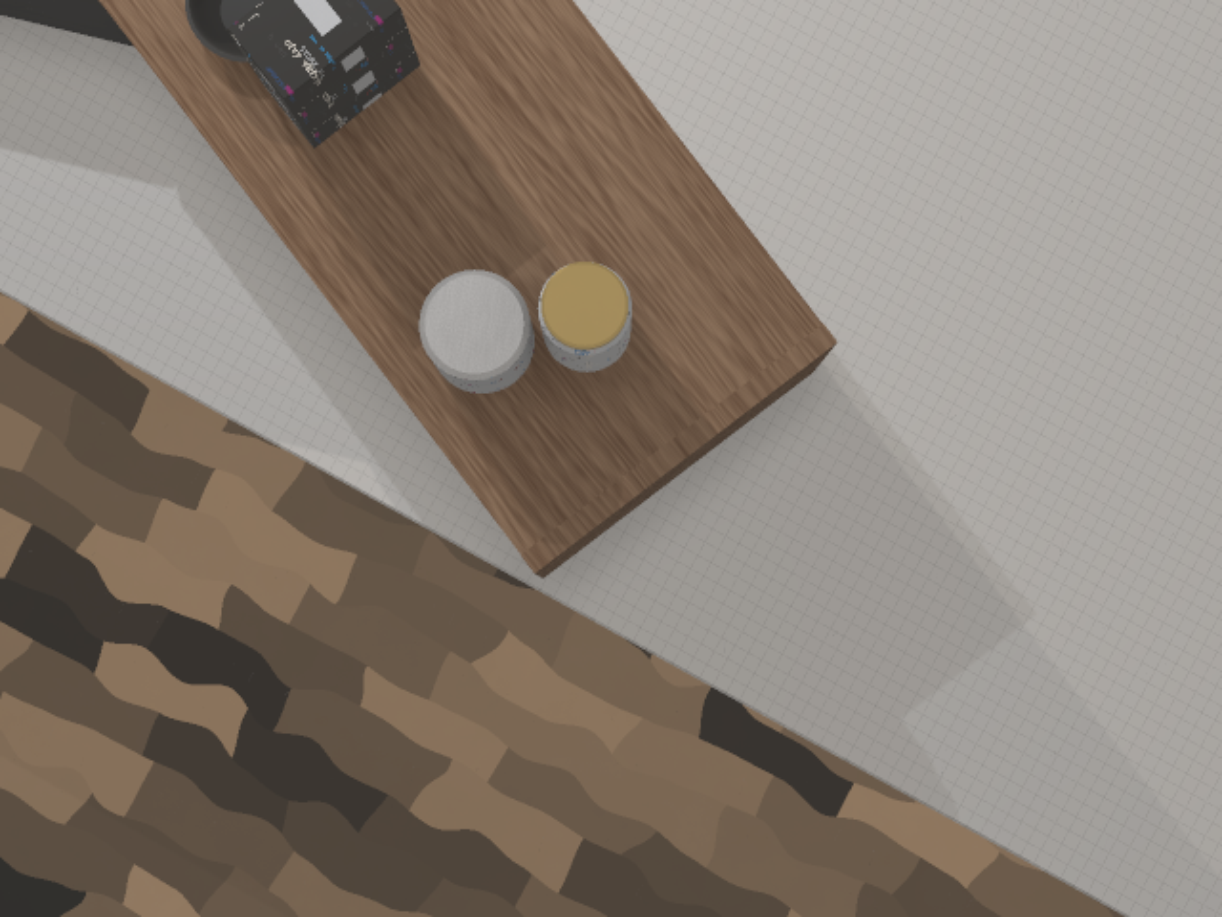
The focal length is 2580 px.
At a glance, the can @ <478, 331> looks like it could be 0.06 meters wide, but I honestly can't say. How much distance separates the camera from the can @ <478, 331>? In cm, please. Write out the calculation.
Real span ≈ 7.2 cm
Opposite edges: (434, 360), (524, 300)
Apparent span = sqrt((524 - 434)^2 + (360 - 300)^2) = 108 px
Depth = focal length * real span / apparent span = 2580 * 7.2 / 108 = 172.0 cm
